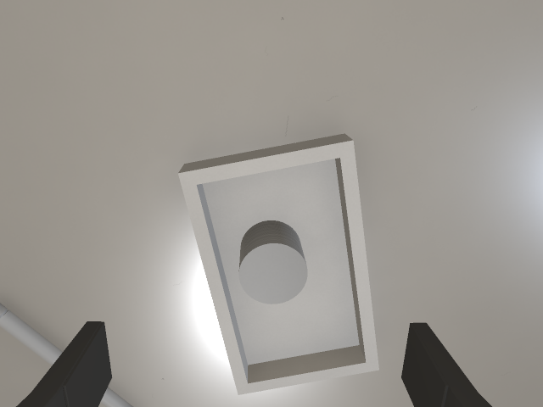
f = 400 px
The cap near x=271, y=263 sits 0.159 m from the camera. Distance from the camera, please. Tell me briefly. 0.159 m, as you mentioned.
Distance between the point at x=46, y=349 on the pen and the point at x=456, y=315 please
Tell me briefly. 0.204 m
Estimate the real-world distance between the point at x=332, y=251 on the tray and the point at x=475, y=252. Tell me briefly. It comes to 0.071 m.
